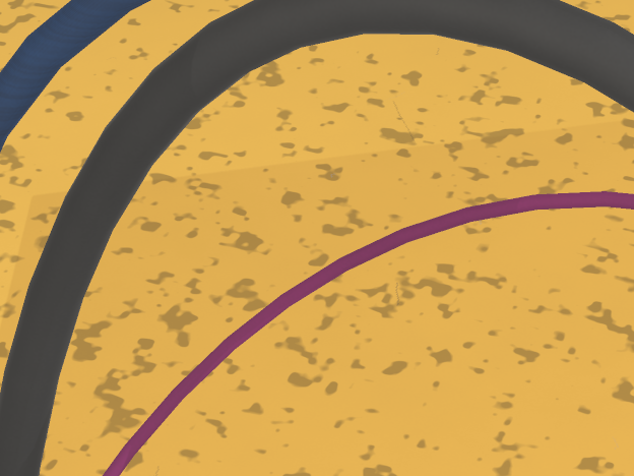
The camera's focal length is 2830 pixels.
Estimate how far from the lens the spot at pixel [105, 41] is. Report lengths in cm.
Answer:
Maybe 112.9 cm.
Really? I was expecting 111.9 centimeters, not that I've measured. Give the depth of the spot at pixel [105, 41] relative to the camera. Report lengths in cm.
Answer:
It's roughly 112.9 cm from the lens.
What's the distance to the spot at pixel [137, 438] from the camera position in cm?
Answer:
The depth is 75.7 cm.
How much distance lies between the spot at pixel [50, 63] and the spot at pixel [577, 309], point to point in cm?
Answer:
roughly 36 cm
